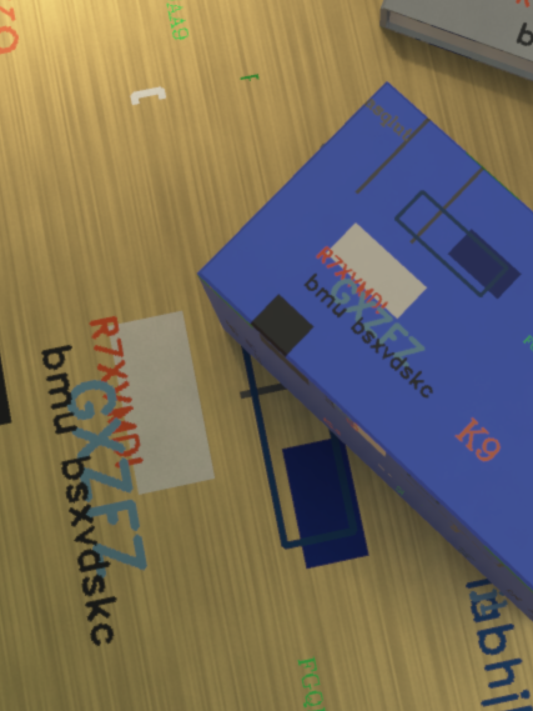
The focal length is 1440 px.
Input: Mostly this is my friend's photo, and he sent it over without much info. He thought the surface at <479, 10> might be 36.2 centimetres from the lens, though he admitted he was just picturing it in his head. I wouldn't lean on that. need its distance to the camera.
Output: 42.6 centimetres
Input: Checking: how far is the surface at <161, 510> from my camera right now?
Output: 42.3 centimetres
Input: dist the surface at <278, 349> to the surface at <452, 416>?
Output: 4.5 centimetres
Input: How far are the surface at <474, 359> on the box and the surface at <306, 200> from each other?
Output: 5.7 centimetres
